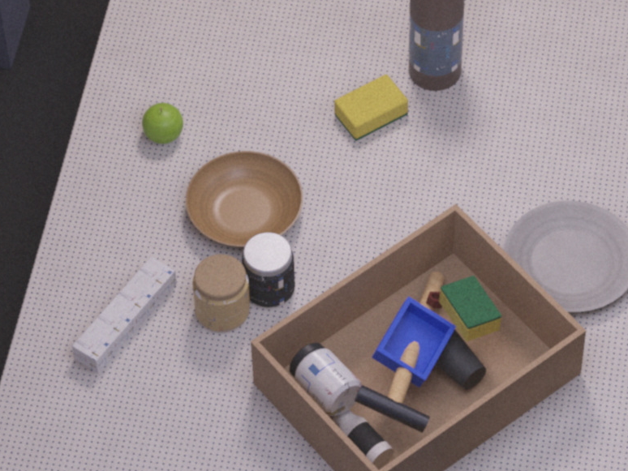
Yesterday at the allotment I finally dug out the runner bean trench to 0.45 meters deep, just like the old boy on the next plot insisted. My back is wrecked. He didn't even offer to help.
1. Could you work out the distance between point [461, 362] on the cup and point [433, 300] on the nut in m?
Around 0.11 meters
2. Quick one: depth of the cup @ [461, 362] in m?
Around 4.07 meters
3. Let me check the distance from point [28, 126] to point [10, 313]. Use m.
Around 0.45 meters
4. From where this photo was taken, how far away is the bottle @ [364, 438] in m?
Around 4.02 meters
